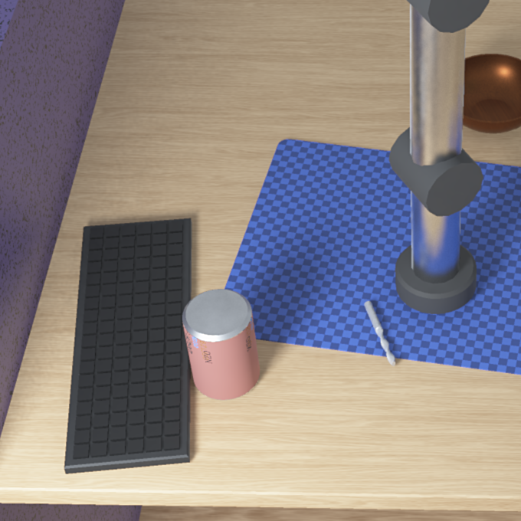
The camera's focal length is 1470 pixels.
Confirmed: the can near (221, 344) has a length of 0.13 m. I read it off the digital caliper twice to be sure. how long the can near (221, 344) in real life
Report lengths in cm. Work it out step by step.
Physical span = 13.0 cm (from the question)
Answer: 13.0 cm
